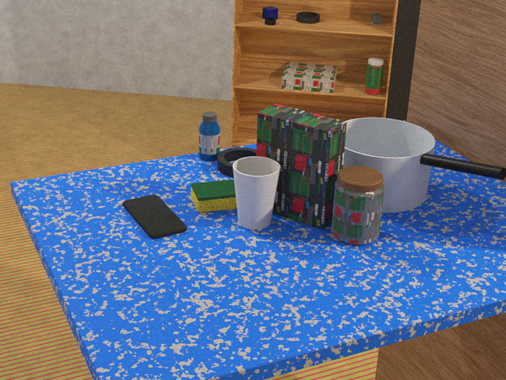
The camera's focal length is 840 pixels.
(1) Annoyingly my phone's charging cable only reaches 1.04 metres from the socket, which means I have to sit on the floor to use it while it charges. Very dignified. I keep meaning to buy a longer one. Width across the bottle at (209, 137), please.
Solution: It measures about 0.04 metres.
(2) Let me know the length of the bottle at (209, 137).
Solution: 0.11 metres end to end.
